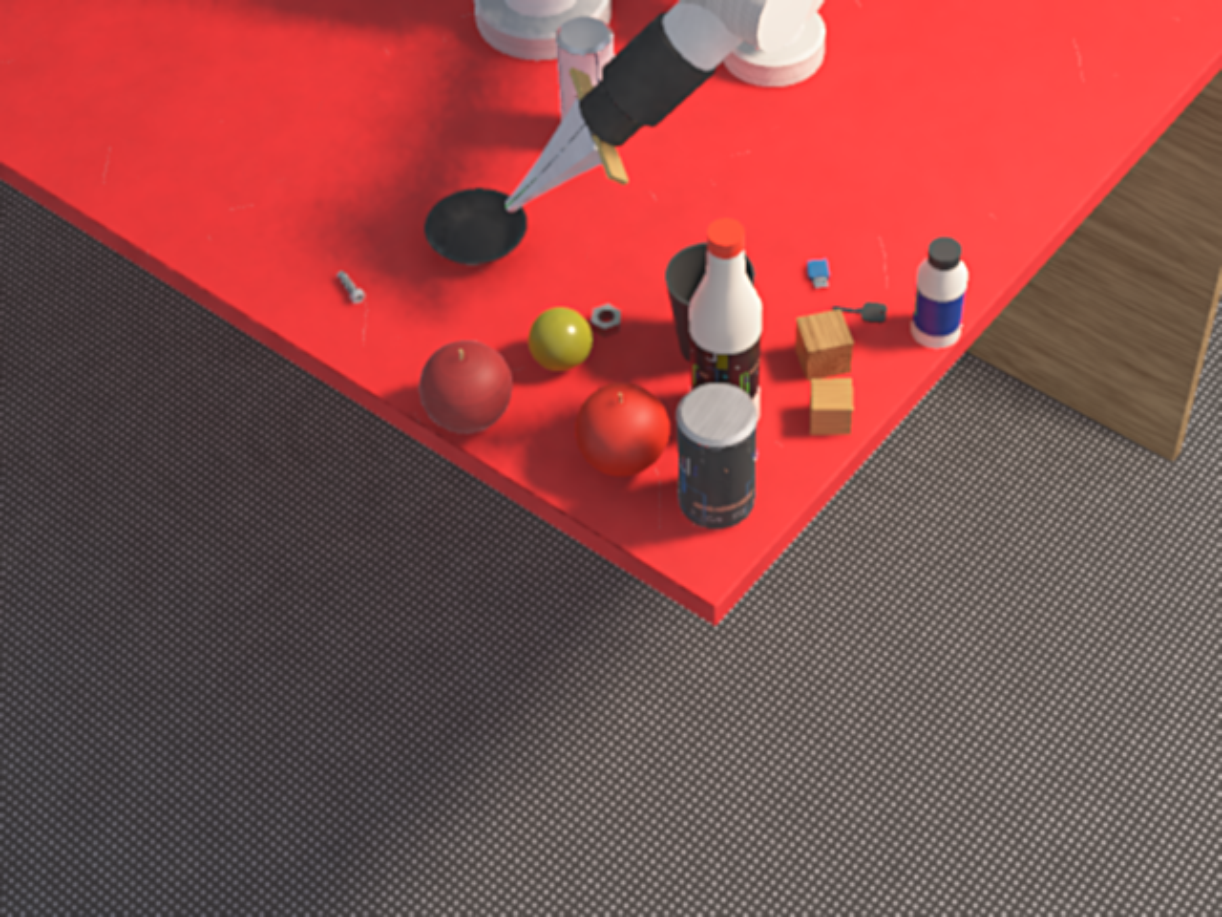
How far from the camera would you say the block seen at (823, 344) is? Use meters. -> approx. 2.06 metres
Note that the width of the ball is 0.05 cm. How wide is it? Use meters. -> I think there's been a mix-up: it looks like 0.05 metres, not 0.05 cm.
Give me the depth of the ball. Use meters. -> approx. 2.06 metres
